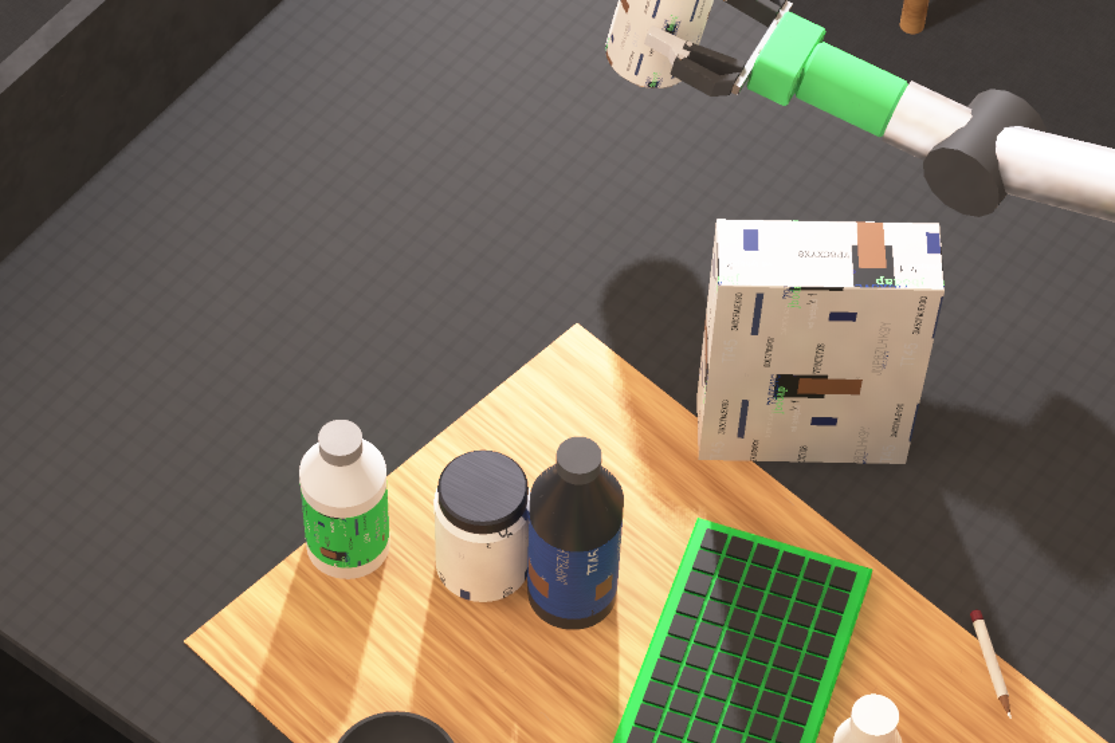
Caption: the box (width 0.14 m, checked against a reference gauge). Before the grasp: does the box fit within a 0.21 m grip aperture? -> Yes
